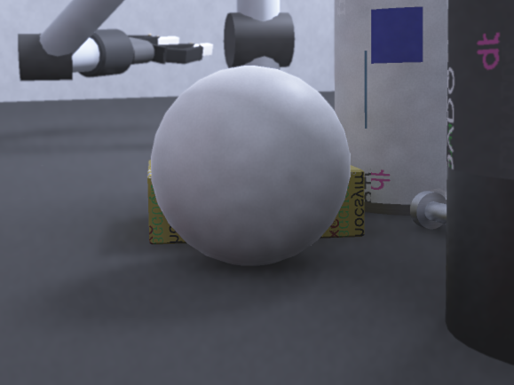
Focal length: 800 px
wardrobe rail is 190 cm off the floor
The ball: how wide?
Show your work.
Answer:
Distance ≈ 25.8 cm
Endpoints: (151, 165), (349, 165)
Size in the image = 349 − 151 = 198 px
Physical size = distance × size in the image ÷ focal length = 25.8 × 198 ÷ 800 = 6.4 cm
